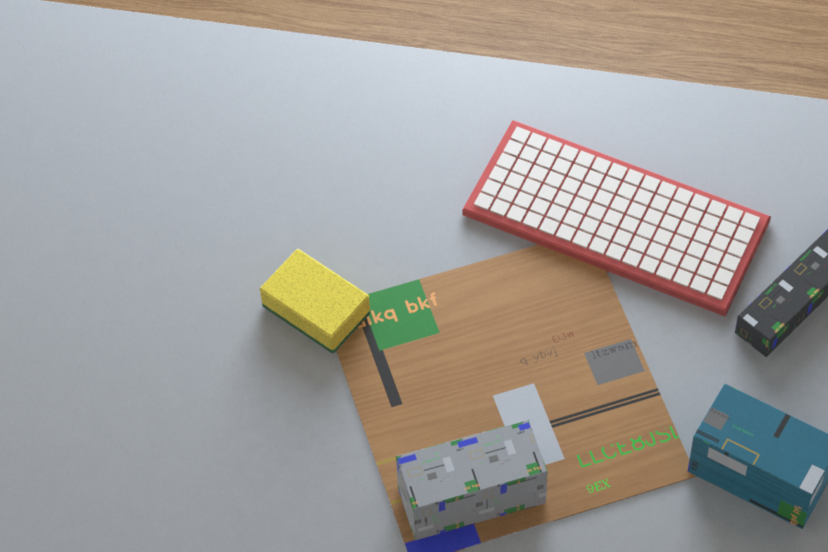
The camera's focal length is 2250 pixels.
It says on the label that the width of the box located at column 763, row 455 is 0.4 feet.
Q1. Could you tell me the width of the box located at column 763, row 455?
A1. 0.4 feet.

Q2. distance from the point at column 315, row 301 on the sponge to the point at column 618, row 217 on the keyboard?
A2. Around 1 foot.

